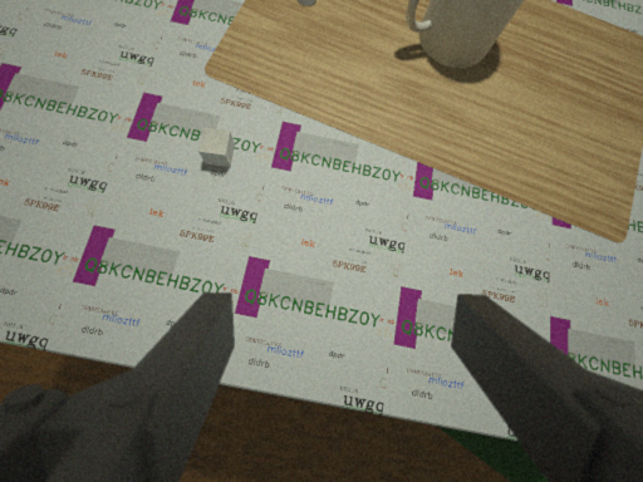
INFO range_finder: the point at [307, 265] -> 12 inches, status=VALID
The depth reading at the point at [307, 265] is 12 inches.
